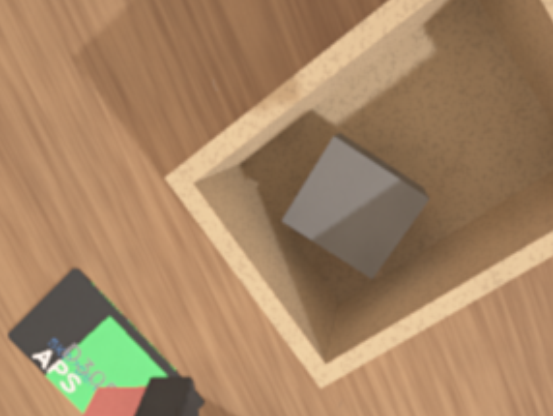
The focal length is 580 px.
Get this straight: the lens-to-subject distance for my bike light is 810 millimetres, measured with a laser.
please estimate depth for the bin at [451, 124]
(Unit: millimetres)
218 millimetres

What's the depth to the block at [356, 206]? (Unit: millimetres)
201 millimetres

